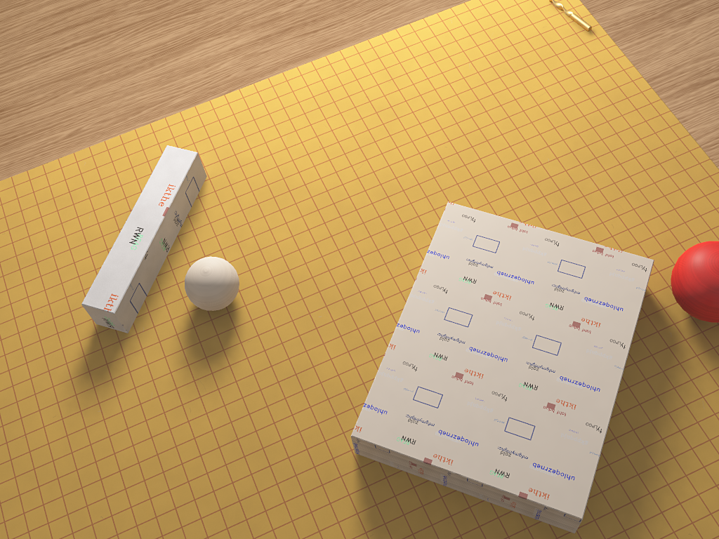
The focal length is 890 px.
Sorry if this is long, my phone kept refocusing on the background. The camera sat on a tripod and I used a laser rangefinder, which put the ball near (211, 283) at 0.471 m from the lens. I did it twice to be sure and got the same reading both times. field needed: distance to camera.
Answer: 0.471 m.
